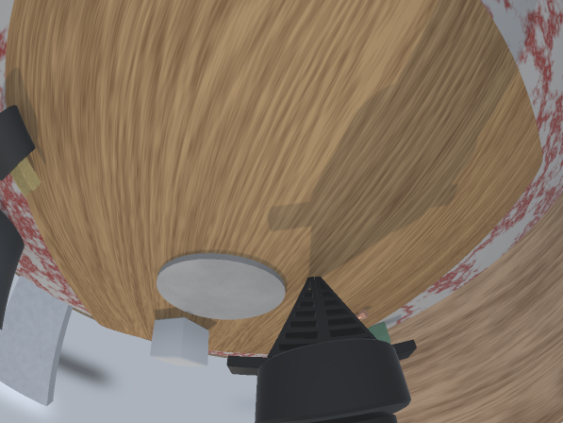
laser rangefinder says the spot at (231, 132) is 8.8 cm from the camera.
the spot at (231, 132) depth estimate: 8.8 cm
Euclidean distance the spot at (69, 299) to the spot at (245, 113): 35.6 cm
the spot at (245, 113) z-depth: 8.3 cm
